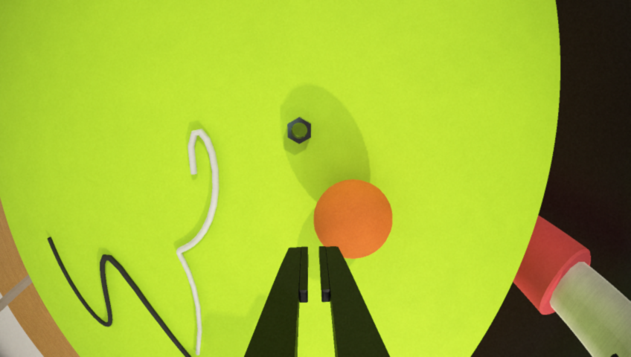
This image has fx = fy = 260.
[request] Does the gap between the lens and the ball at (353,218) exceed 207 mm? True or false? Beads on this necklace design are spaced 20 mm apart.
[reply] False
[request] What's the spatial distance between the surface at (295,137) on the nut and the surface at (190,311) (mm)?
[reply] 178
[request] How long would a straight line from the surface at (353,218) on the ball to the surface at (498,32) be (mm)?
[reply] 157
